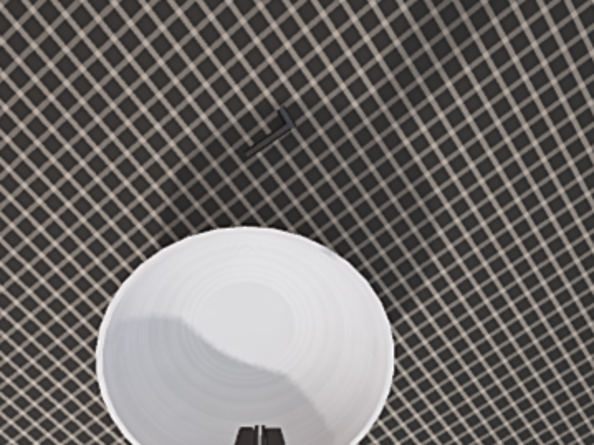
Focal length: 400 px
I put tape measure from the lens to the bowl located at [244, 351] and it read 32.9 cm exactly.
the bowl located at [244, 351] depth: 32.9 cm
